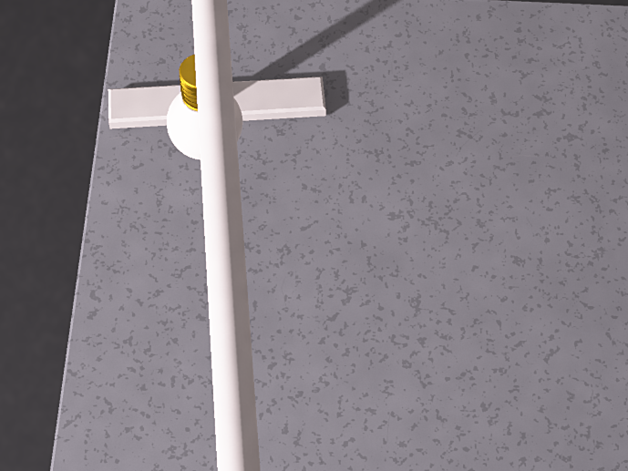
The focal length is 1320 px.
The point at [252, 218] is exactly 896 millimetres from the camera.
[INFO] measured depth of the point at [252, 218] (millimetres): 896
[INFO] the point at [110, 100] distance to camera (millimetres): 925
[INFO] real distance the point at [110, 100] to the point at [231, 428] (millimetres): 563
